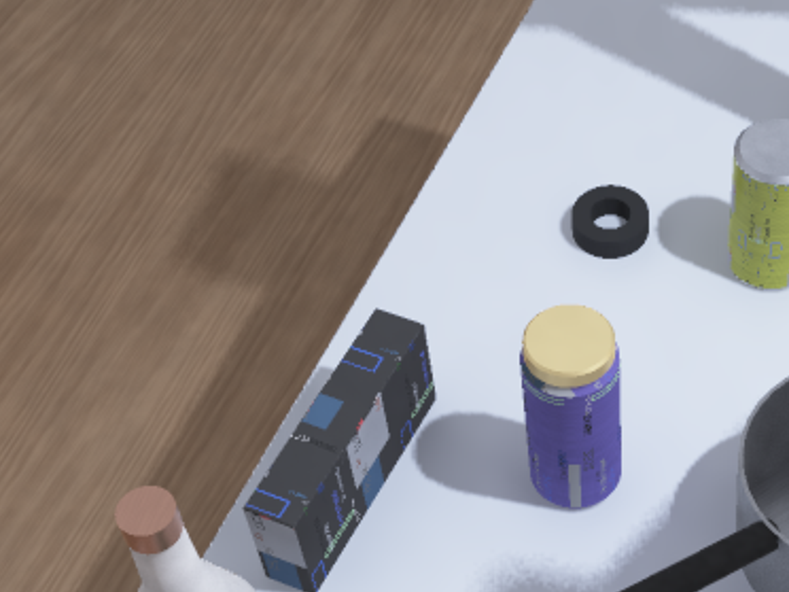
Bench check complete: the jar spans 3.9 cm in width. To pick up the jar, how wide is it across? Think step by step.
True size = 3.9 cm (as stated)
No estimate is needed, so the answer is 3.9 cm.
